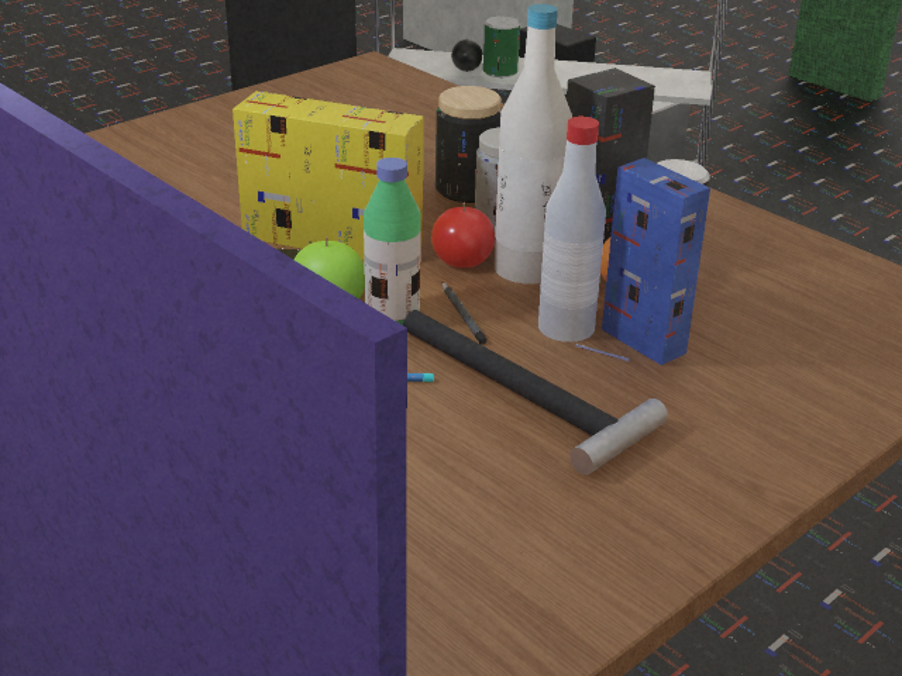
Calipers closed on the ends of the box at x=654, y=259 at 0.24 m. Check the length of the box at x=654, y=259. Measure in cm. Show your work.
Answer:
Actual size = 24.0 cm (as stated)
So the length is 24.0 cm.
